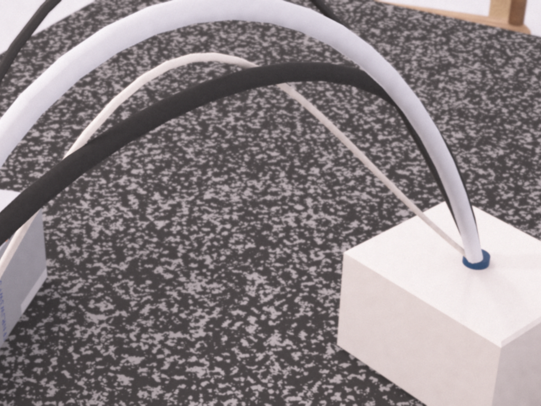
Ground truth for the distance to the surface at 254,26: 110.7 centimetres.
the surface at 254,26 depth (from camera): 110.7 centimetres.
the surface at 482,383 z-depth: 62.3 centimetres.
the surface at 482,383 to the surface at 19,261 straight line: 27.7 centimetres.
